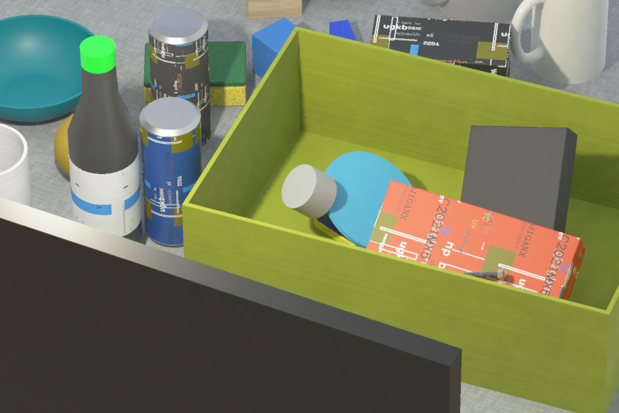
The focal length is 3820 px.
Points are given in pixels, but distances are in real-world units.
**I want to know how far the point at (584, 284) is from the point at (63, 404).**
roughly 2 ft

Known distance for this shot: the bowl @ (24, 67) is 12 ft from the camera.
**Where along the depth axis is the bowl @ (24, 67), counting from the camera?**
12 ft

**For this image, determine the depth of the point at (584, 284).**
roughly 11 ft

